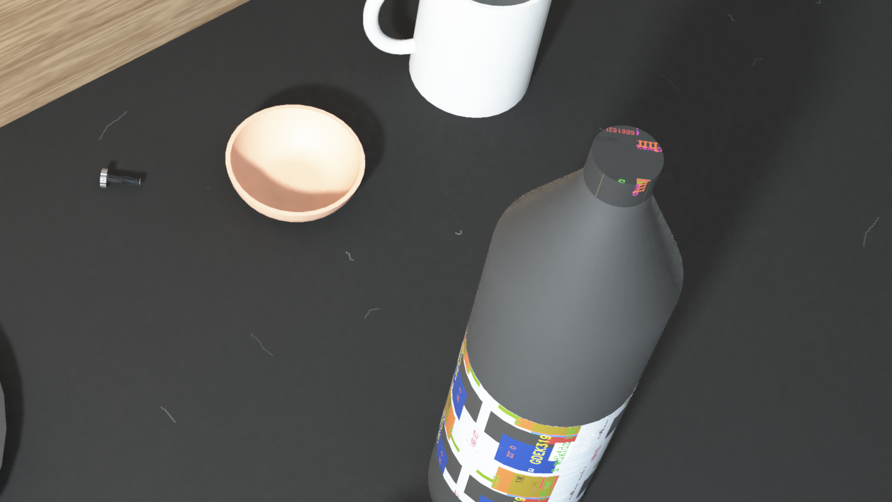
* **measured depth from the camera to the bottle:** 65.2 centimetres.
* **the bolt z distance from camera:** 94.1 centimetres.
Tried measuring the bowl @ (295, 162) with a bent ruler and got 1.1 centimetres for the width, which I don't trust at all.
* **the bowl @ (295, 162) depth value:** 97.1 centimetres.
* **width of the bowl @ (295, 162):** 8.6 centimetres.
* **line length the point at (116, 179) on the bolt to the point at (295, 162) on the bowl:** 11.3 centimetres.
